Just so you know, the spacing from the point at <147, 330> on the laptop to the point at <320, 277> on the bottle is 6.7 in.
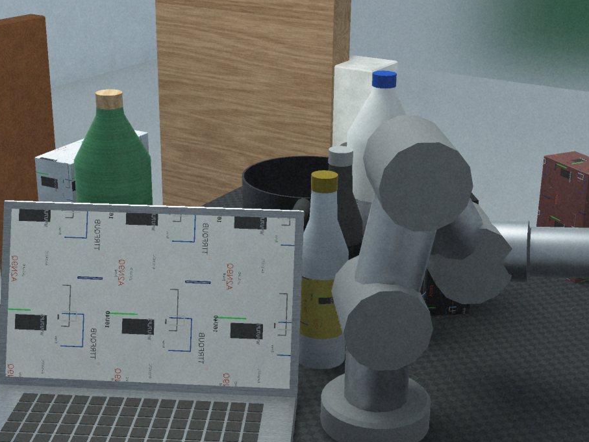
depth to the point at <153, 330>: 35.4 in
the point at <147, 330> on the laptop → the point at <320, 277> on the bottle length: 6.7 in
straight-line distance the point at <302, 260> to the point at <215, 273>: 3.4 in
